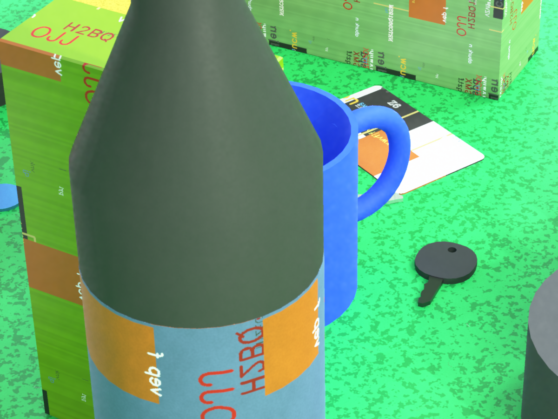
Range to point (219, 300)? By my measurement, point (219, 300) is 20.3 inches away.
20.3 inches
